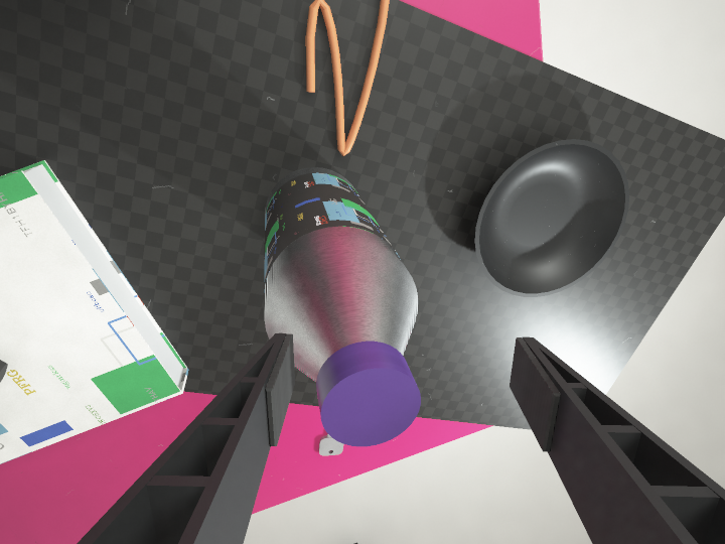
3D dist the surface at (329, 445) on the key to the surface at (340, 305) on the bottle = 264 mm
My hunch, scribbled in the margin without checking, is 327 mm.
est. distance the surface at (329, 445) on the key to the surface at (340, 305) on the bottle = 264 mm
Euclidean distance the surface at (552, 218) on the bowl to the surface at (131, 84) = 275 mm
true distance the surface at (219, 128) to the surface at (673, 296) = 1550 mm
